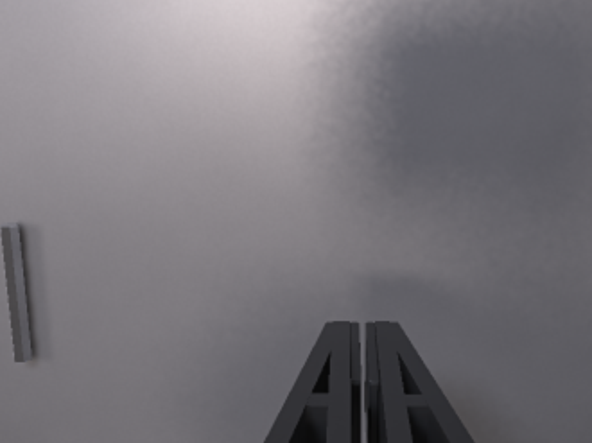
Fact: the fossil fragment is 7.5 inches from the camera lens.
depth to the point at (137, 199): 6.2 inches
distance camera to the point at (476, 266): 6.1 inches
